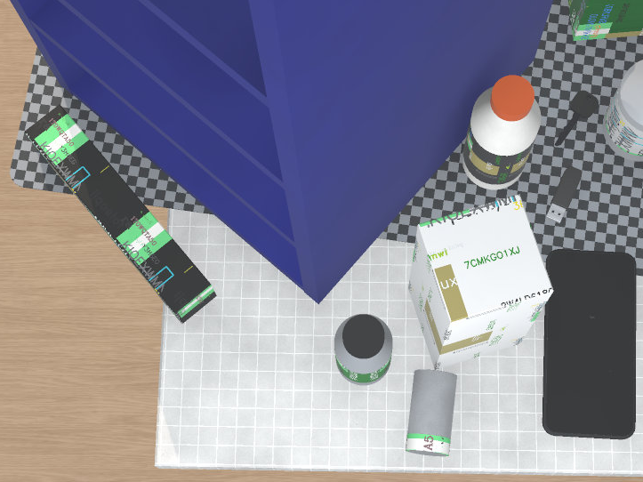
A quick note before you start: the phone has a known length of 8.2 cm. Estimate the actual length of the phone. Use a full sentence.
The longest visible dimension of the phone is 8.2 cm.

